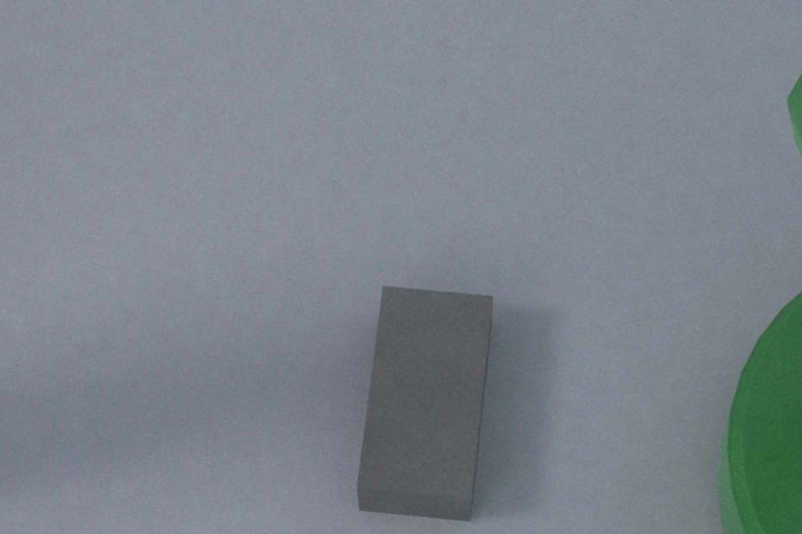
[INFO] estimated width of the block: 3.4 cm.
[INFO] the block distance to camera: 67 cm.
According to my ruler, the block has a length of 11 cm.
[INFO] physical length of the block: 11 cm.
